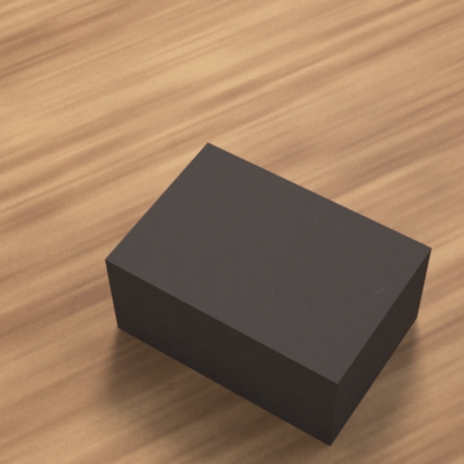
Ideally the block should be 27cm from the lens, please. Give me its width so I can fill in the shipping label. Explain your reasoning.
Depth ≈ 27.6 cm
Opposite edges: (144, 214), (392, 353)
Apparent span = √((392 − 144)² + (353 − 214)²) = 284 px
Focal length ≈ 1120 px
True span = depth × apparent span ÷ focal length = 27.6 × 284 ÷ 1120 = 7.0 cm
